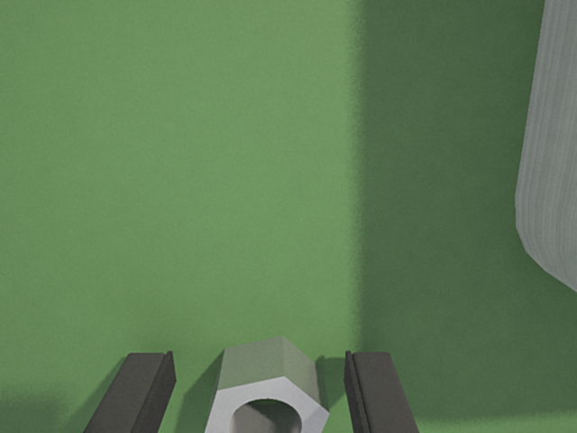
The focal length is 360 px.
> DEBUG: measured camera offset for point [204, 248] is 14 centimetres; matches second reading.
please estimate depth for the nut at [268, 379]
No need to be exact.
The depth is 13 centimetres.
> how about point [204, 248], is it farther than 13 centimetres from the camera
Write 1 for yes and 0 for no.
1
